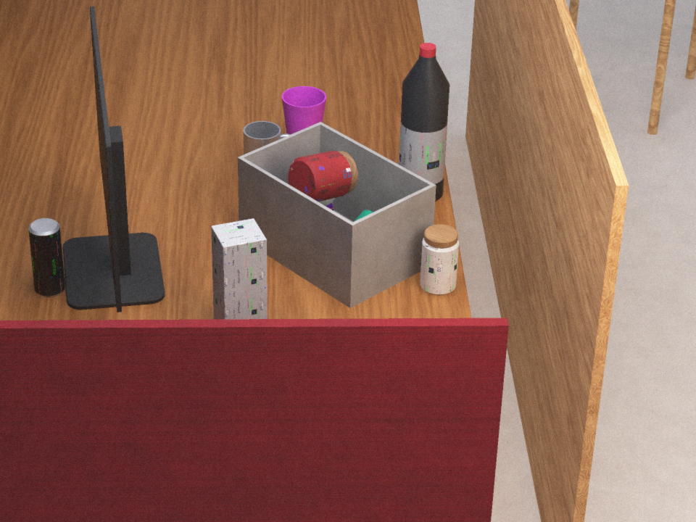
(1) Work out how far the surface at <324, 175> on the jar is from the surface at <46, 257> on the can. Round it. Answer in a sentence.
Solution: Taking depth into account, the surface at <324, 175> on the jar and the surface at <46, 257> on the can are 0.5 meters apart.
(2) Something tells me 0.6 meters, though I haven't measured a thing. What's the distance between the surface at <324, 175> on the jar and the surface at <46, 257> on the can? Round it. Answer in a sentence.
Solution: The 3D distance between the surface at <324, 175> on the jar and the surface at <46, 257> on the can comes to 0.5 meters.
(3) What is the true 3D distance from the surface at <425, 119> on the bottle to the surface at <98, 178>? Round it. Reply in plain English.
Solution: Straight-line distance, the surface at <425, 119> on the bottle to the surface at <98, 178>: 0.7 meters.
